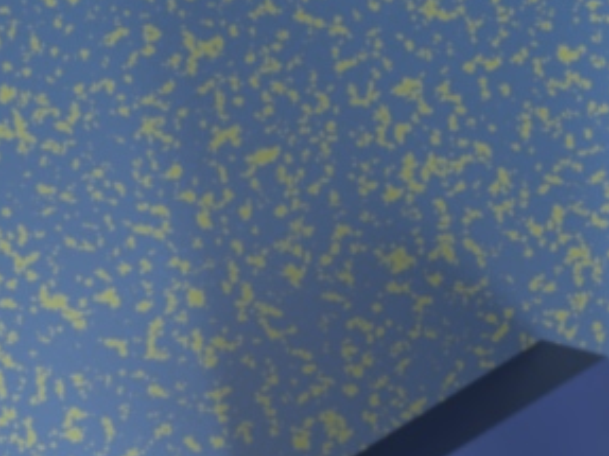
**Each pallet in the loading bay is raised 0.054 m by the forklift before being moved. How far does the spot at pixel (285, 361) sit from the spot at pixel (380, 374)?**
0.016 m

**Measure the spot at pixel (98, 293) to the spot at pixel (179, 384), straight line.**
0.02 m

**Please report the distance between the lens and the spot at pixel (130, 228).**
0.187 m

